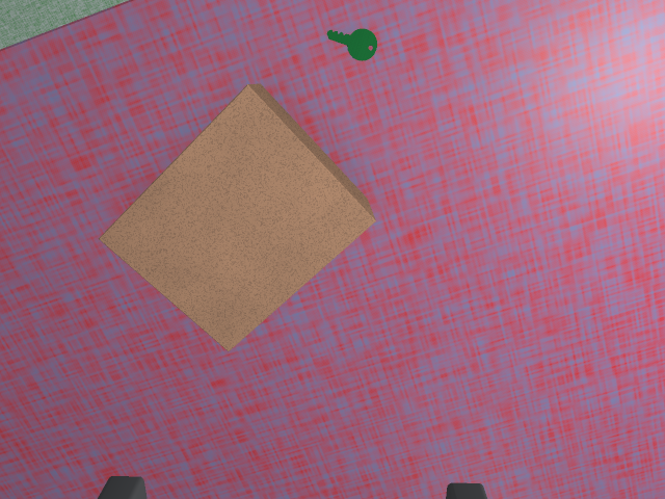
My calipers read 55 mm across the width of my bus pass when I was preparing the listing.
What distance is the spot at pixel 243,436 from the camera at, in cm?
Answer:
The camera is 55.6 centimetres from the spot at pixel 243,436.
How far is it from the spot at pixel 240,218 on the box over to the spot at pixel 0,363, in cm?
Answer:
I'd say 33.6 centimetres.
